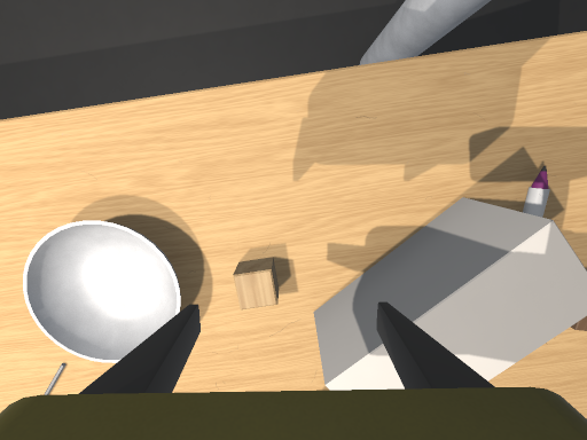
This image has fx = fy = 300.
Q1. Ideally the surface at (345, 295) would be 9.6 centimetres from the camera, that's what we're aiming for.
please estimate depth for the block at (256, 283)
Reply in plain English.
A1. I'd say 24 centimetres.

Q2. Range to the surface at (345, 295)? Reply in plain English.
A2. Approximately 26.4 centimetres.

